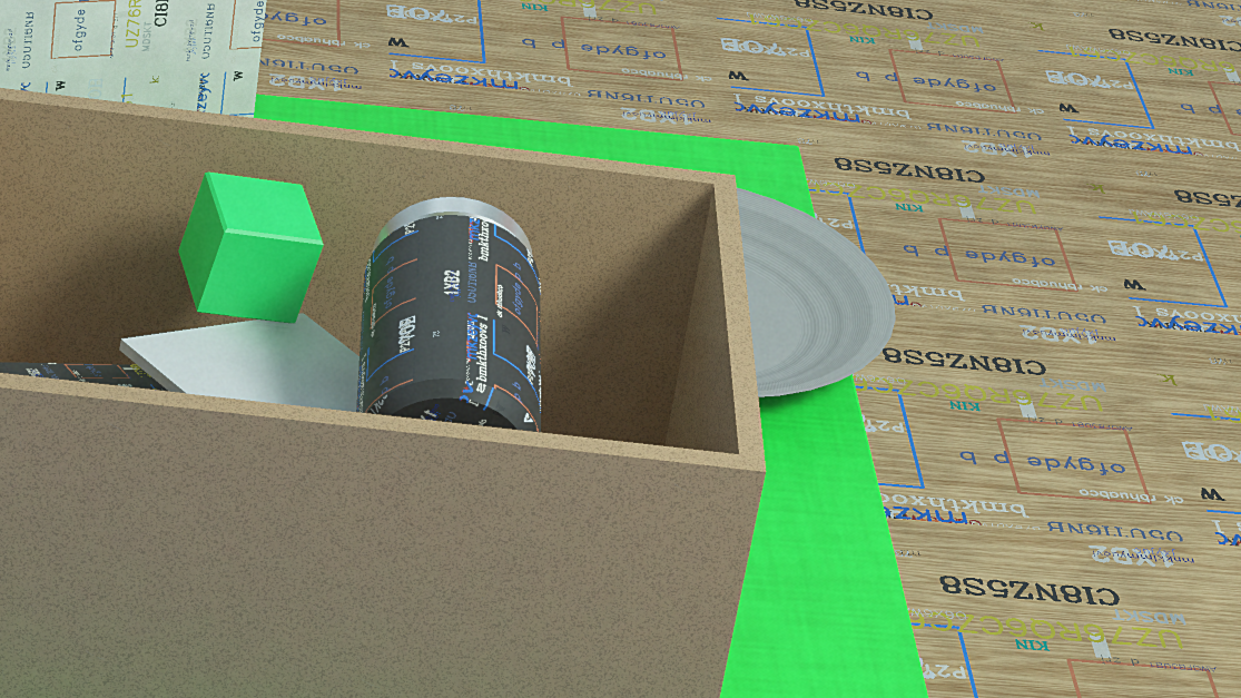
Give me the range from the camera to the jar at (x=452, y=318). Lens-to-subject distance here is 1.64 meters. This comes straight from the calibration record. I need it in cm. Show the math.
Distance from the camera: about 164.0 cm (as stated)
No estimate is needed, so the answer is 164.0 cm.
